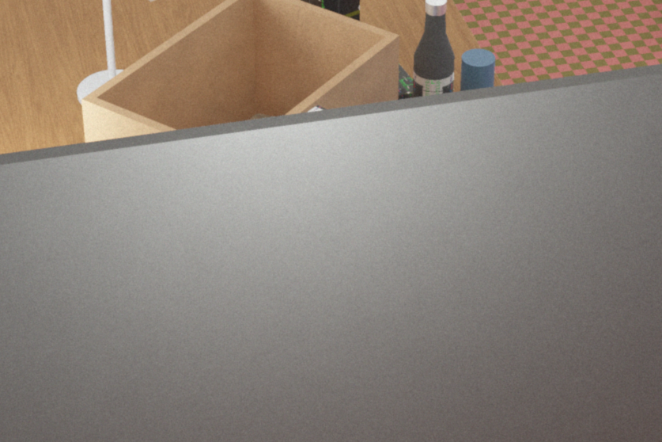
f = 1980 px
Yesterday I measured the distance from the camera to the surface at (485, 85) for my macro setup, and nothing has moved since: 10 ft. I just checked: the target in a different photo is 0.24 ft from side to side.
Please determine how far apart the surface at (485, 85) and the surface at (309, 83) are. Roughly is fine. 1 ft.
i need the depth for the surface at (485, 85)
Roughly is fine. 10 ft.
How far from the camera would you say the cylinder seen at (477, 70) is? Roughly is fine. 10 ft.
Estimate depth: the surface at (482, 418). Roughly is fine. 8 ft.
